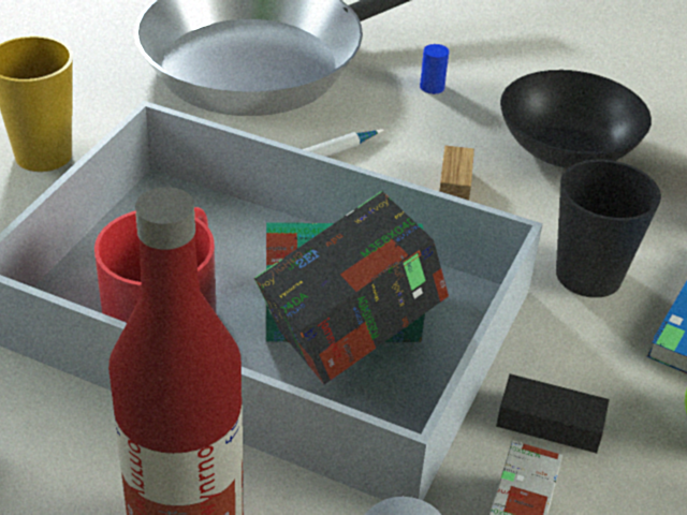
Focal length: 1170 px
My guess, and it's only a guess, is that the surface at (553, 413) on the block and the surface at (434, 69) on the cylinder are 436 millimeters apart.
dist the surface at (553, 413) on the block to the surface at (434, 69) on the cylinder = 465 millimeters.
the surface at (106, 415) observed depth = 878 millimeters.
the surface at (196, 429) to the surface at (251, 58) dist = 682 millimeters.
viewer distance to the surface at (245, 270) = 1005 millimeters.
